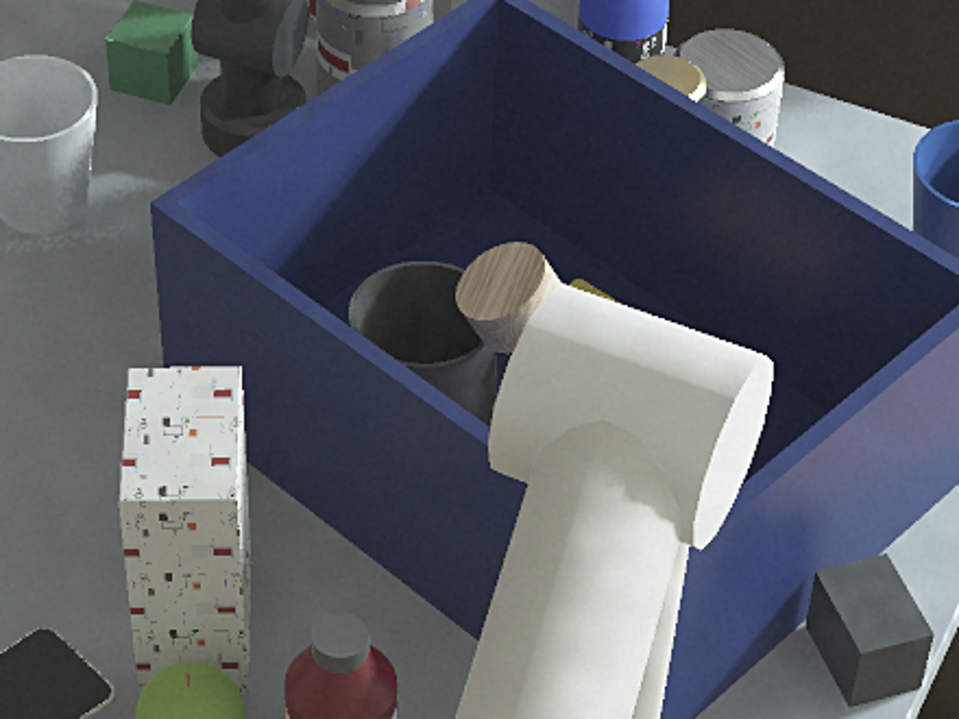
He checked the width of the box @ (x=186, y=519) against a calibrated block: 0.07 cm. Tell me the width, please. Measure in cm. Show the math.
0.07 cm can't be right, so I'll go by the picture.
Distance ≈ 140.8 cm
Edge pixels: (123, 533), (249, 530)
Apparent span = √((249 - 123)² + (533 - 530)²) = 126 px
Focal length ≈ 2610 px
True span = distance × apparent span / focal length = 140.8 × 126 / 2610 = 6.8 cm
